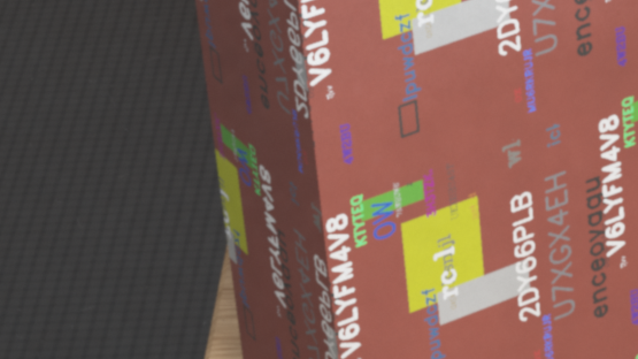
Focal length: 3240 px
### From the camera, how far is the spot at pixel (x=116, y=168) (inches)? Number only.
95

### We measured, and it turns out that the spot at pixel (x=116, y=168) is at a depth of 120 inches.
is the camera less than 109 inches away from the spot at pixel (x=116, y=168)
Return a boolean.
false

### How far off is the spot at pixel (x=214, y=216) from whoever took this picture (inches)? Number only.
116

